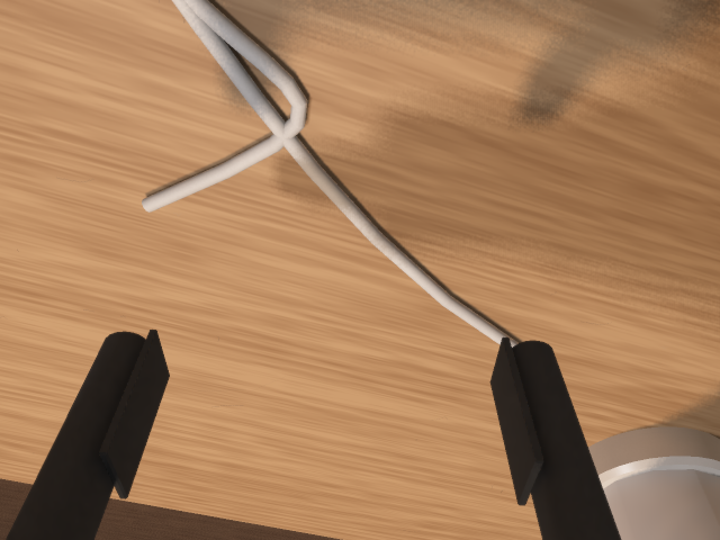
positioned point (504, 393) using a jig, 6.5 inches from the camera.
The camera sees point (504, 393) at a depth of 6.5 inches.
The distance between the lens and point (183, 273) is 12.2 inches.
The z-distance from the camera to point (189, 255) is 11.8 inches.
